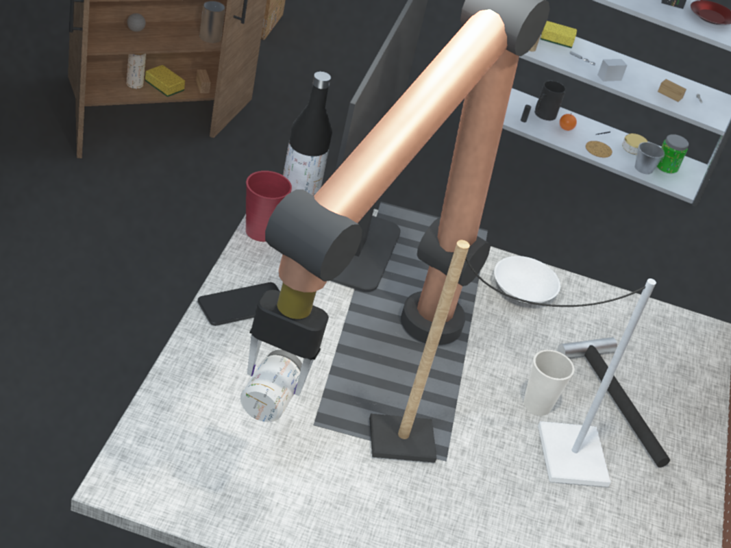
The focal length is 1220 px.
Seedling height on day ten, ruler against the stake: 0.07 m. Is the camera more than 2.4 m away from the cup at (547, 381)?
No.
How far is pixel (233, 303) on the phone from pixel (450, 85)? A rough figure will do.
0.7 m.
